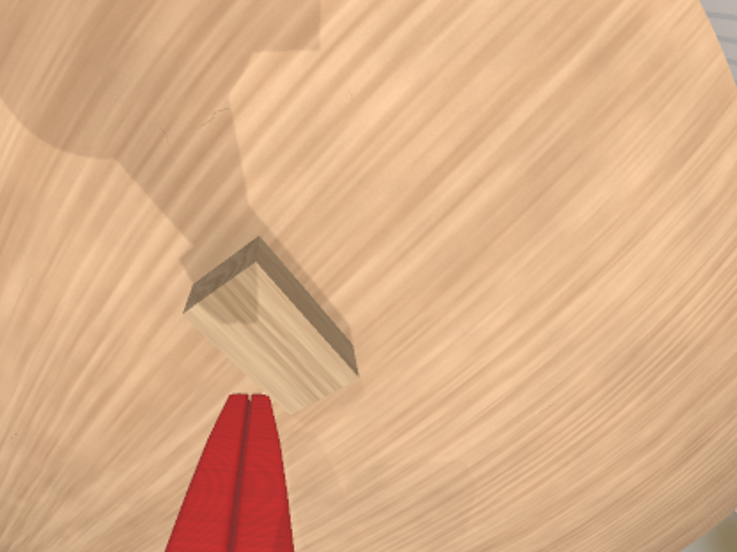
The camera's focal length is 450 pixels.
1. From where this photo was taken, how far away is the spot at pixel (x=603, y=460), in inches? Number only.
11.2
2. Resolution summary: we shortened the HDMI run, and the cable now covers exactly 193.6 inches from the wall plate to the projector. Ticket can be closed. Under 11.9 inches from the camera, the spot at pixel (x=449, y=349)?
yes
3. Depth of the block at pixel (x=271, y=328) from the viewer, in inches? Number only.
6.3
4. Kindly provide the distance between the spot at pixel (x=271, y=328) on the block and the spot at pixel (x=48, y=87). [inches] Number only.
4.8
